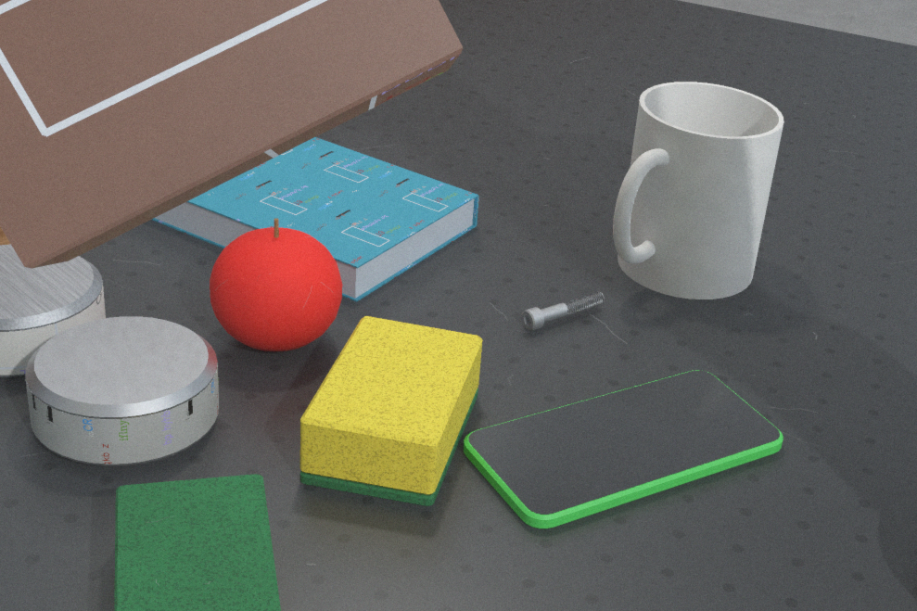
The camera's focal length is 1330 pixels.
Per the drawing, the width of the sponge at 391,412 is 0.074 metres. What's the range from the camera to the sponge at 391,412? 0.611 metres
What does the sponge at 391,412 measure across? 0.074 metres
